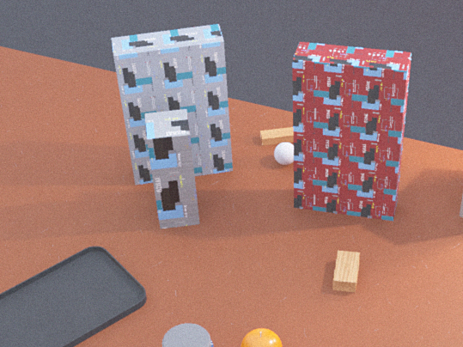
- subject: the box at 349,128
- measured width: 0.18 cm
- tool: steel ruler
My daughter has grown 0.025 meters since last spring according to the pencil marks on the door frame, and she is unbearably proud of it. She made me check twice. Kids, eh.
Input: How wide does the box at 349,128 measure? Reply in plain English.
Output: It looks closer to 0.18 meters, so I'd double-check that 0.18 cm.
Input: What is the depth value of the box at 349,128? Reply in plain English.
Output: 1.53 meters.
